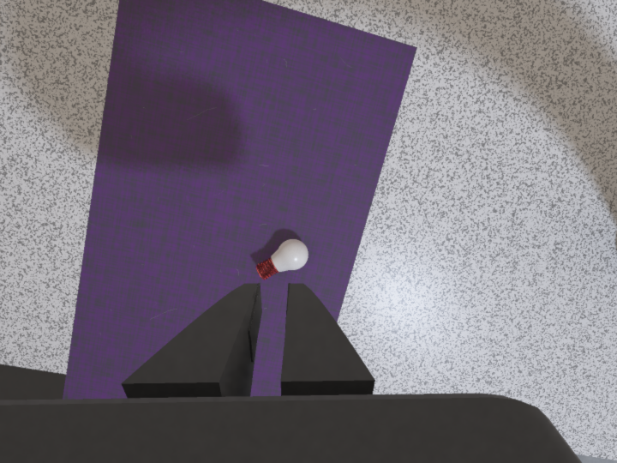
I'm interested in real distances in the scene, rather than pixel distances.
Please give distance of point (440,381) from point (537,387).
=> 11 cm.
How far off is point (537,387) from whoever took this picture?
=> 31.1 cm.
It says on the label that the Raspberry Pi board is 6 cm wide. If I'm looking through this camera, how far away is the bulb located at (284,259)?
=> 25.1 cm.
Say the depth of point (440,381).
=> 30.6 cm.
